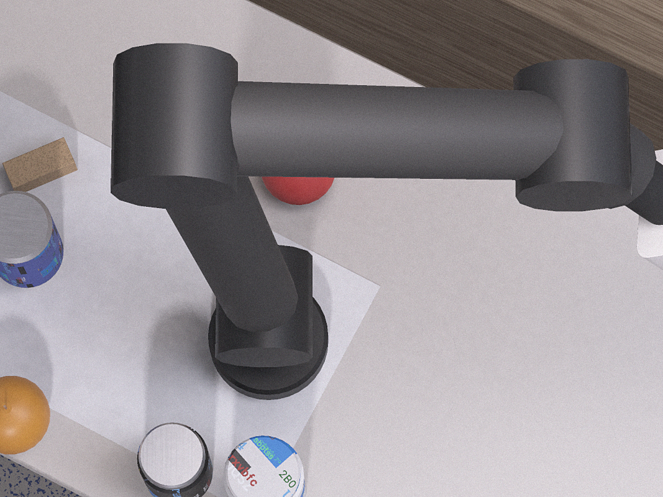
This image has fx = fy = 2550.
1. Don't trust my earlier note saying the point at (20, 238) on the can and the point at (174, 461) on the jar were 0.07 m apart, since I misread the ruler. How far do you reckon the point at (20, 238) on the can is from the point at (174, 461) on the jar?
Approximately 0.27 m
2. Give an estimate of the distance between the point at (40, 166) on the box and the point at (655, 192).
Approximately 0.76 m
